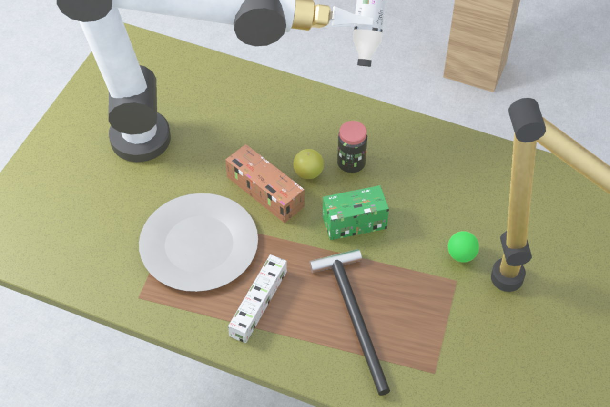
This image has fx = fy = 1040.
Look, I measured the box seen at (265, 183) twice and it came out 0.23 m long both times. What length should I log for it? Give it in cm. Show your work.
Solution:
True span = 23.0 cm, as given
There's nothing to calculate: the length is 23.0 cm.
